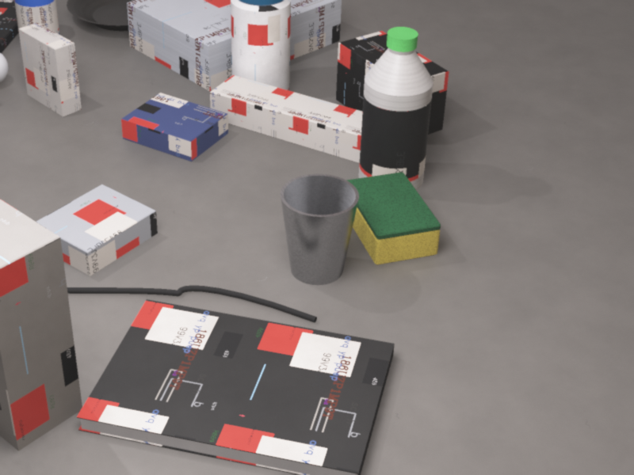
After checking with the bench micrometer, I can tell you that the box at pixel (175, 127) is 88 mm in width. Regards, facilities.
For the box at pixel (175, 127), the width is 88 mm.
